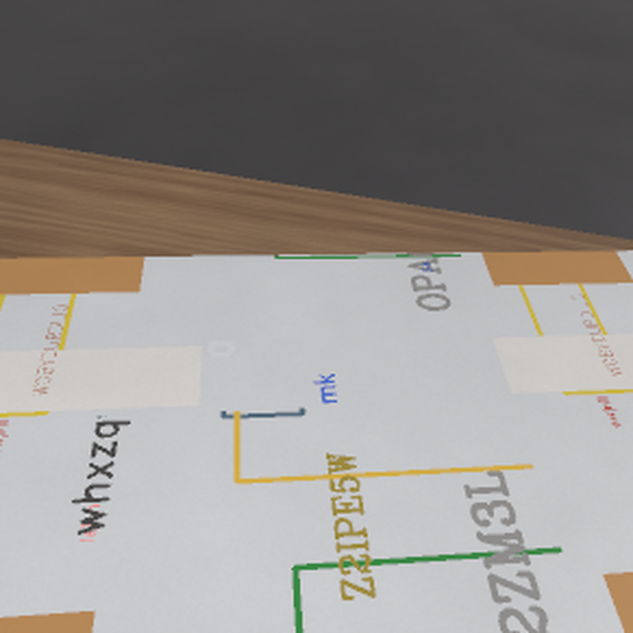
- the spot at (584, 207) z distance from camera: 235 mm
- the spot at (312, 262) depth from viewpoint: 208 mm
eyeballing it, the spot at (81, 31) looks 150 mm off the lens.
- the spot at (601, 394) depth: 173 mm
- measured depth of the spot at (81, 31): 320 mm
